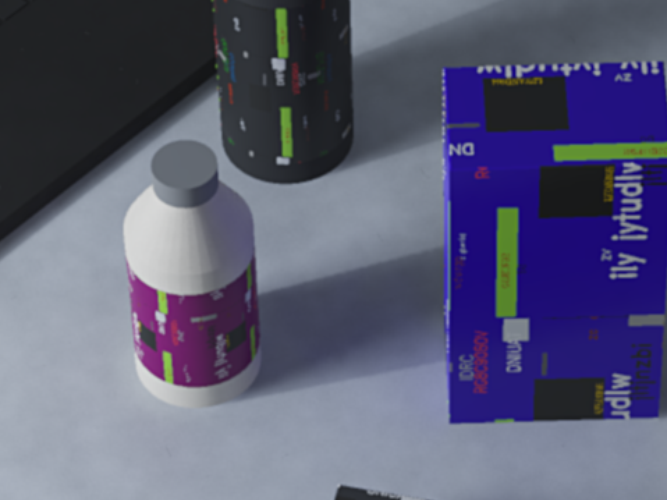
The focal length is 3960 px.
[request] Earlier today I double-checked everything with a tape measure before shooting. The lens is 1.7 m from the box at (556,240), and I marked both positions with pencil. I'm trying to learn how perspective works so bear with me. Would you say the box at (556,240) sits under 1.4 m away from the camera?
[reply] nope
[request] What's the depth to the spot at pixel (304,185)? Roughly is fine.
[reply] 1.9 m
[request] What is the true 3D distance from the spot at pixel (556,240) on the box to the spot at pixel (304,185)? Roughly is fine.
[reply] 0.2 m
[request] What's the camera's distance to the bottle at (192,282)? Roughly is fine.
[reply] 1.7 m
